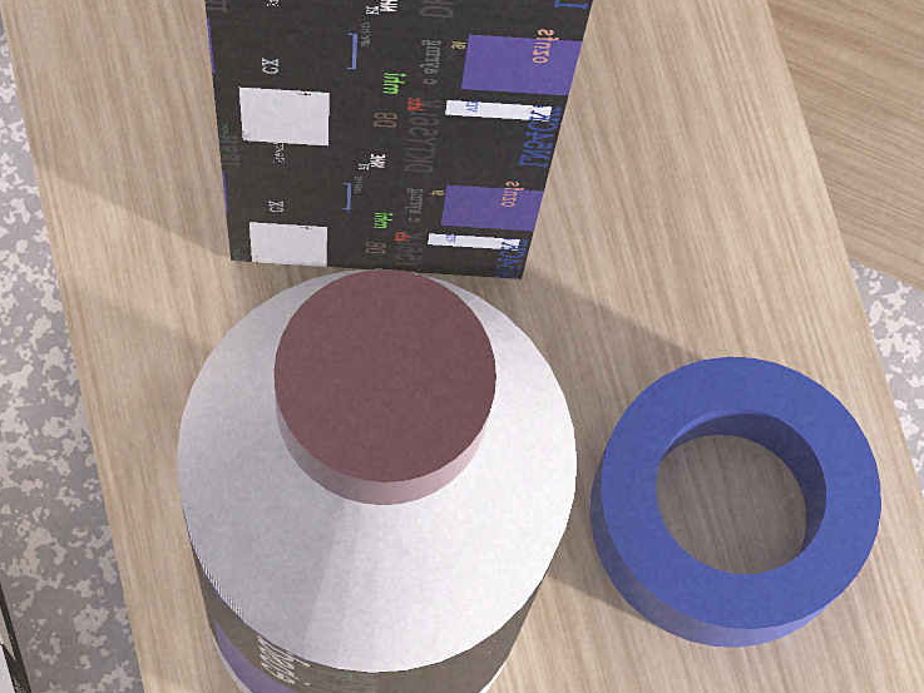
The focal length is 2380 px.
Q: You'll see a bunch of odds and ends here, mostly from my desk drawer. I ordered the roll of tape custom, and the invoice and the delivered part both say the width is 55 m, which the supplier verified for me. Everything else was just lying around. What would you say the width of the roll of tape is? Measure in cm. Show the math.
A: 55 m can't be right, so I'll go by the picture.
Depth ≈ 45.3 cm
Endpoints: (629, 604), (835, 398)
Size in the image = √((835 - 629)² + (604 - 398)²) = 291 px
Physical size = depth · size in the image / focal length = 45.3 · 291 / 2380 = 5.5 cm
